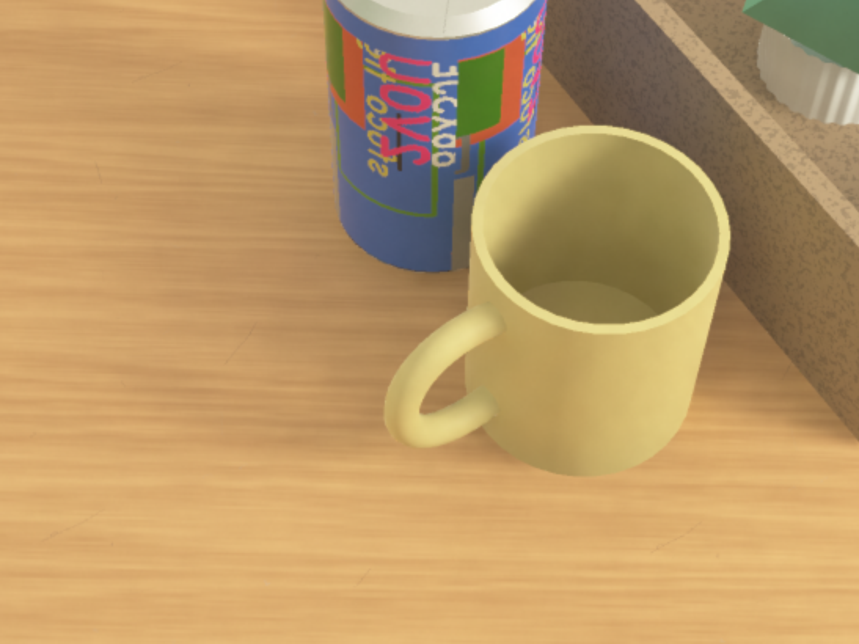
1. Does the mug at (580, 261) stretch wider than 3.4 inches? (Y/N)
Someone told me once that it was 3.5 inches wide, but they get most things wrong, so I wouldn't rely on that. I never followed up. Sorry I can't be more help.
N
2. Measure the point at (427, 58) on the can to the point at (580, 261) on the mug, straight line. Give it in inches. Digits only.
4.2
